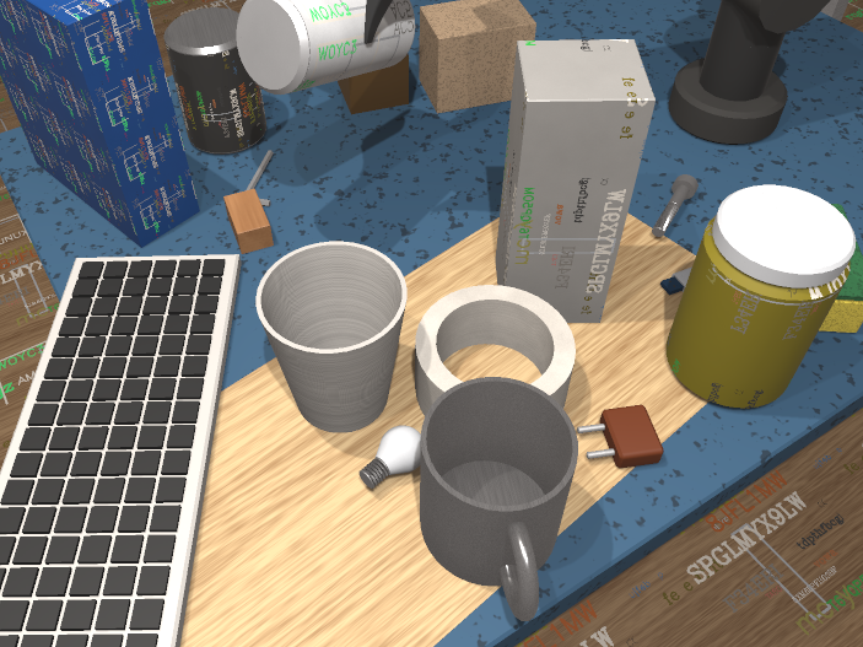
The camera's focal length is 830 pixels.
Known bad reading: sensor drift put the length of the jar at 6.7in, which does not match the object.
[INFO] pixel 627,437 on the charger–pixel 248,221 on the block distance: 13in.
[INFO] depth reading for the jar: 18.7in.
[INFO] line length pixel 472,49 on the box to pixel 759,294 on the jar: 14.8in.
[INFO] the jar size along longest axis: 5.7in.
